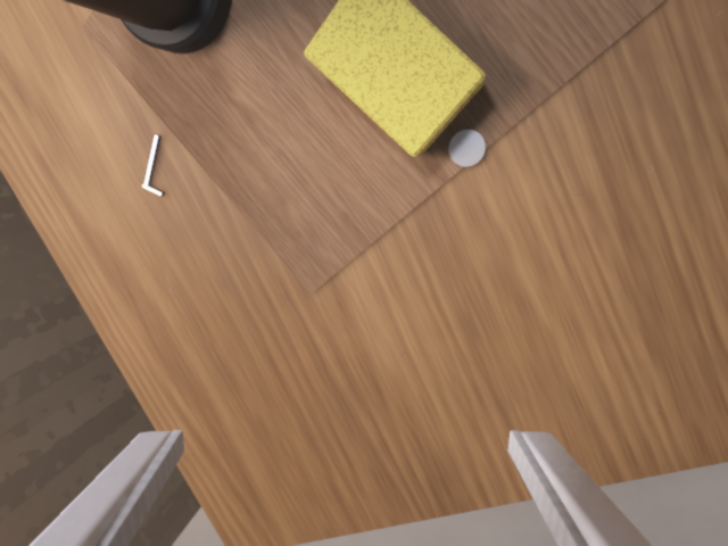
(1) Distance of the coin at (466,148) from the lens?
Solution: 307 mm
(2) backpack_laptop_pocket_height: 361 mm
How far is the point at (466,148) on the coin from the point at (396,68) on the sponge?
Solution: 74 mm
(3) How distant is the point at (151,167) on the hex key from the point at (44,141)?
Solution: 111 mm
